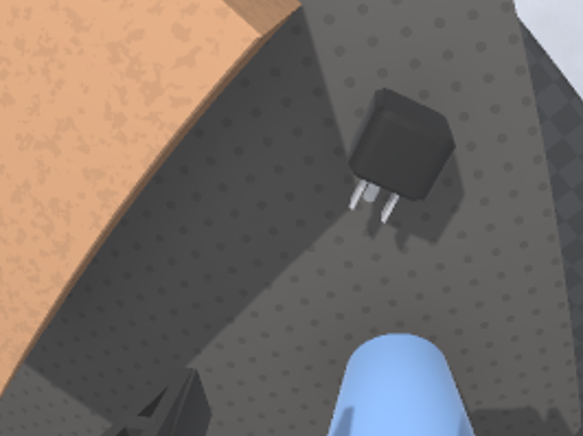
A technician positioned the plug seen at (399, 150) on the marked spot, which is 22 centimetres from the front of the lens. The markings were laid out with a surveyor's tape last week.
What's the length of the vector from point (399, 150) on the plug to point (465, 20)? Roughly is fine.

Roughly 7 centimetres

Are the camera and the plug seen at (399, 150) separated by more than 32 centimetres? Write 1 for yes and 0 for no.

0

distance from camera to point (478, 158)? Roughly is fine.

Roughly 26 centimetres

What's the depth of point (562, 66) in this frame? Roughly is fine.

Roughly 108 centimetres

